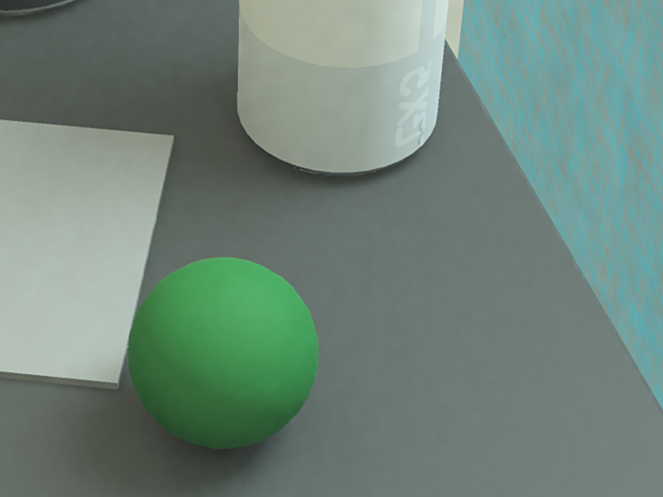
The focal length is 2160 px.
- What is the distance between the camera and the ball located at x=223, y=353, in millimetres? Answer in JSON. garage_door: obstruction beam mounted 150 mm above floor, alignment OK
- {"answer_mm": 462}
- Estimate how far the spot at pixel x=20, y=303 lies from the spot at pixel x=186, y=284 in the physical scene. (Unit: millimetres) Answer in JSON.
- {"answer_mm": 65}
